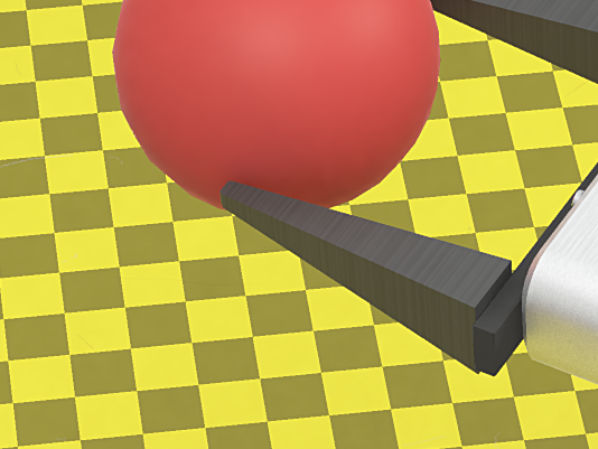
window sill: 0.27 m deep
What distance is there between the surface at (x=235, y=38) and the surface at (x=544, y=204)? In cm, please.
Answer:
47.6 cm
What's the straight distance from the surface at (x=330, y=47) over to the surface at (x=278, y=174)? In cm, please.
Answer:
3.4 cm
